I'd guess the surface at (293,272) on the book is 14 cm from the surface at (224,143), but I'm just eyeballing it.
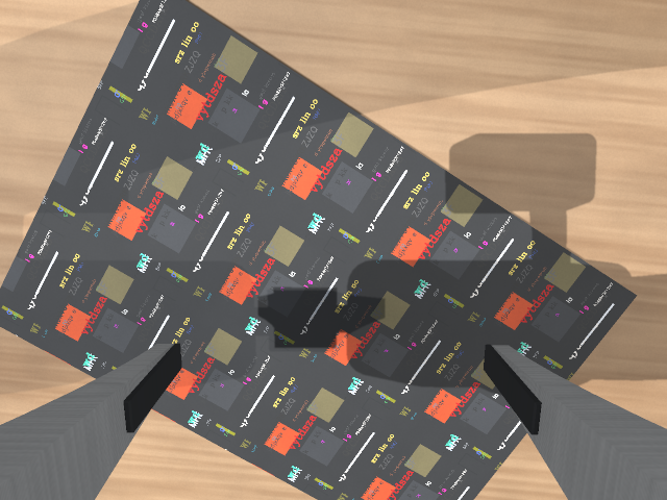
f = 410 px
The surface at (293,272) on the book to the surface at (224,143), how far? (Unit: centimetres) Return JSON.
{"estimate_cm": 6.3}
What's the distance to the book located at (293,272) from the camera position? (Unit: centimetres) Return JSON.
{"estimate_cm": 18.6}
